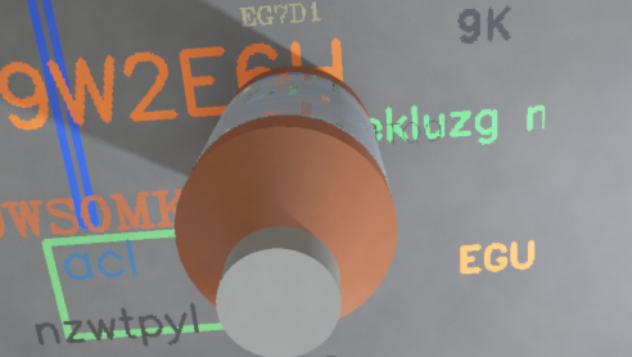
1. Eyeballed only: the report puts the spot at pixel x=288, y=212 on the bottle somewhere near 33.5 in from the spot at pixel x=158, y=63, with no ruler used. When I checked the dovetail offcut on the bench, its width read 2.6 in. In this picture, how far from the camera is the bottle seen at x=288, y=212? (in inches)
around 6.9 in
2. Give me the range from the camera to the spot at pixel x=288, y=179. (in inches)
around 7.1 in
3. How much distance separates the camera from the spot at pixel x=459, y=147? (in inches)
around 11.5 in
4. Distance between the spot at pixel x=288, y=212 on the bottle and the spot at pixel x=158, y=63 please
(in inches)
around 5.2 in
